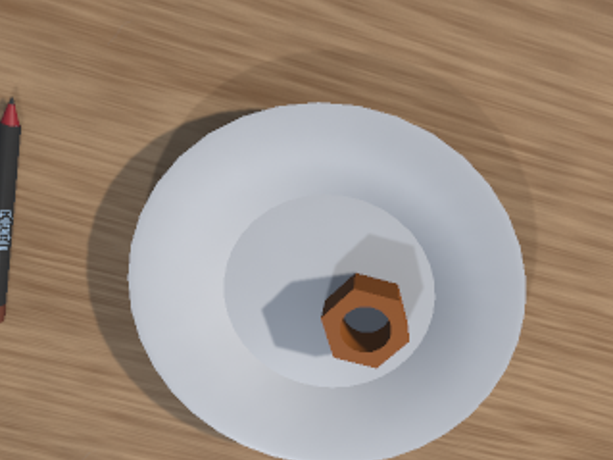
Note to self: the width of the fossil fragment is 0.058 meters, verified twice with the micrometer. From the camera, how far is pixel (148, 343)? That's 0.222 meters.
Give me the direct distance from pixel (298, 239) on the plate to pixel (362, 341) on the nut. Roughly 0.05 meters in a straight line.
